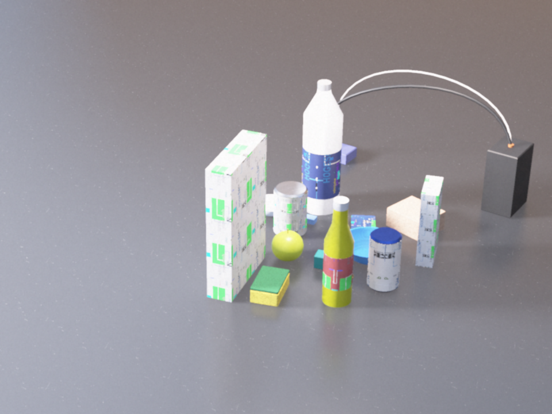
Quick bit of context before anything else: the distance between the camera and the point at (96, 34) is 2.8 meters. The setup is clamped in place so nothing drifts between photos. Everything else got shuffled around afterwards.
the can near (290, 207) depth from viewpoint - 1.96 meters.
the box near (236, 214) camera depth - 1.77 meters.
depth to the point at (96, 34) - 2.8 meters.
